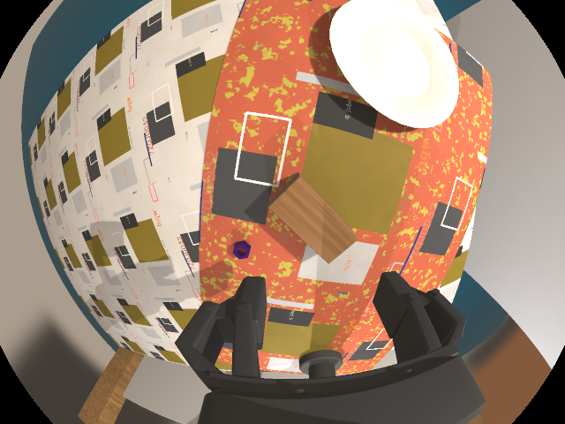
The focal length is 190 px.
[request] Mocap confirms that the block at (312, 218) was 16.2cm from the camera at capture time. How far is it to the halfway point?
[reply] That comes to 8.1cm.
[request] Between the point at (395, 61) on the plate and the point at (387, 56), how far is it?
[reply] It comes to 1.1cm.
